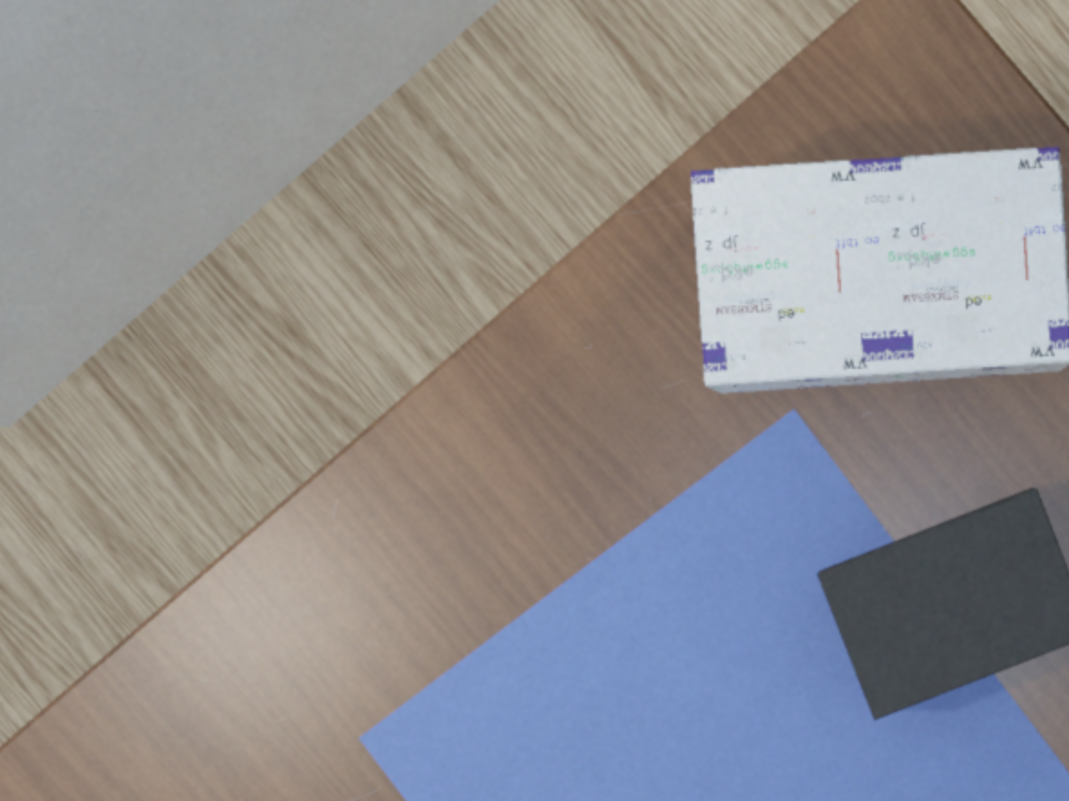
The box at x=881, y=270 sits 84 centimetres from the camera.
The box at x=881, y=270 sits 84 centimetres from the camera.
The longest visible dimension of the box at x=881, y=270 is 12.4 centimetres.
